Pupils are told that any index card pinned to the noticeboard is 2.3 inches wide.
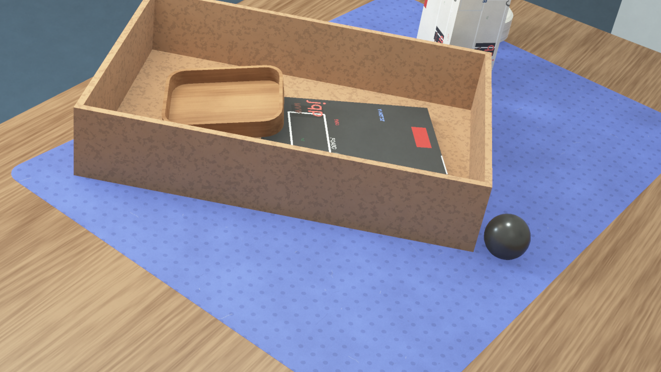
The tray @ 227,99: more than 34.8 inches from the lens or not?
yes
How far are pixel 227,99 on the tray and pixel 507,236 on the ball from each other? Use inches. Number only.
13
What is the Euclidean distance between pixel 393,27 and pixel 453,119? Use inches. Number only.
8.5
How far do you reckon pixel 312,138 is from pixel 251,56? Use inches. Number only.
6.6
